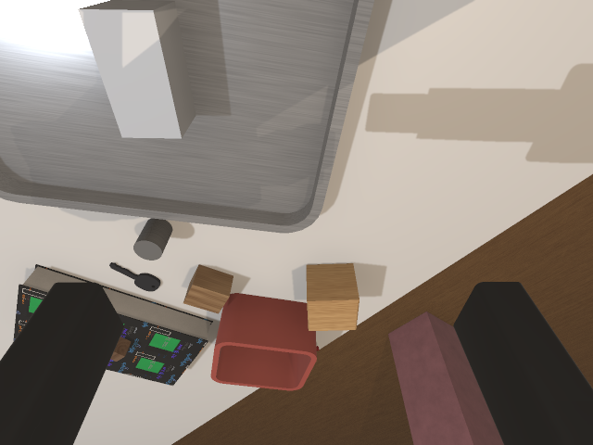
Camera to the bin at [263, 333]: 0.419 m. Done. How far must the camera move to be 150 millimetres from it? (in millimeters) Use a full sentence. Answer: That comes to 269 millimetres.
